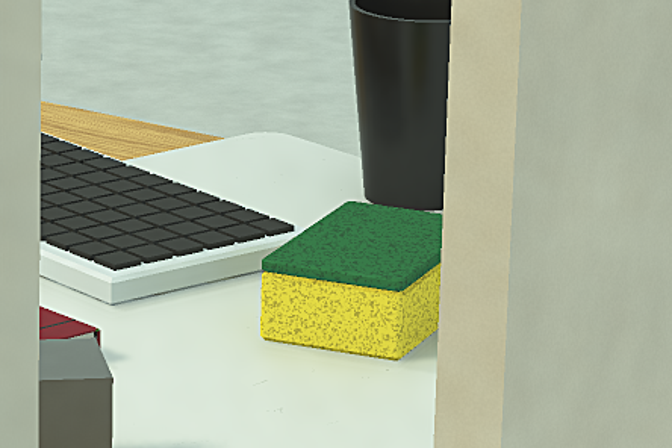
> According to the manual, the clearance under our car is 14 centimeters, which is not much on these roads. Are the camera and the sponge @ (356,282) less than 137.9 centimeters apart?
nope
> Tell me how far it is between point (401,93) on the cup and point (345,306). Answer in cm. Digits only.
23.1
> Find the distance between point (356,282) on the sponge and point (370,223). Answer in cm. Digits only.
8
